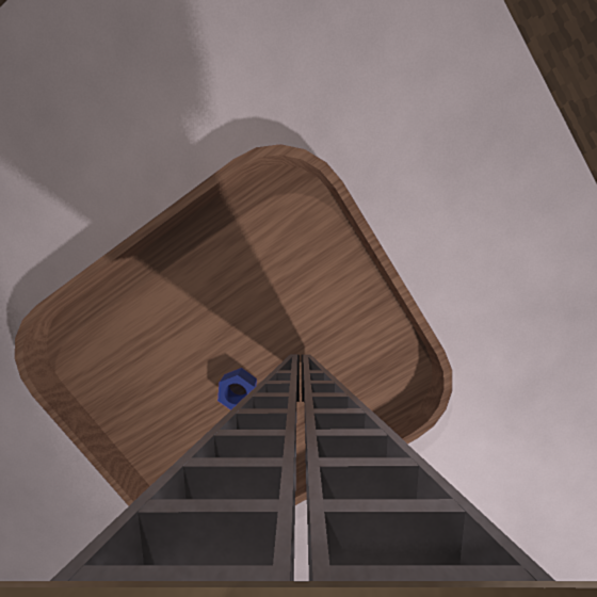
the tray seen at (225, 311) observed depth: 15 centimeters.
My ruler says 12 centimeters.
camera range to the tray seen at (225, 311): 12 centimeters.
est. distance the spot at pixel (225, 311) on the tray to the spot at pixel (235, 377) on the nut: 3 centimeters.
